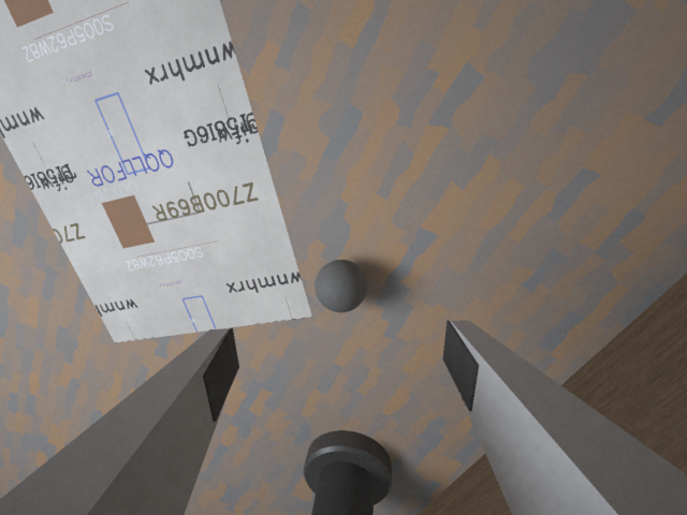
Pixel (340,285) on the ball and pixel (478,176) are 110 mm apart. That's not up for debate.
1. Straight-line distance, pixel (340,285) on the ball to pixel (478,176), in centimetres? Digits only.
11
